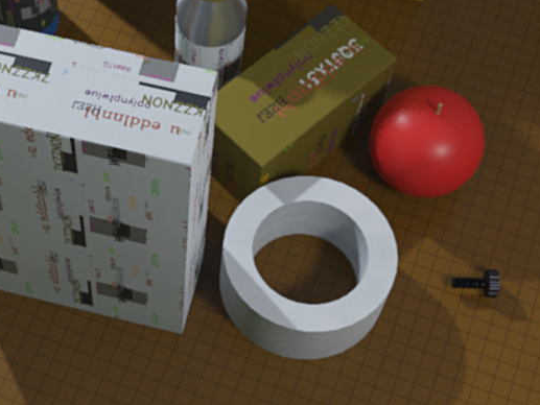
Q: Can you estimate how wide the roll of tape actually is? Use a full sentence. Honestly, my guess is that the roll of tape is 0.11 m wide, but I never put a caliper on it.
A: Measured across, the roll of tape comes to 0.109 m.
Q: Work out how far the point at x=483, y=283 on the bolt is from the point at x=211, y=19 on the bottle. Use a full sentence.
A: A straight line from the point at x=483, y=283 on the bolt to the point at x=211, y=19 on the bottle would be 0.255 m long.
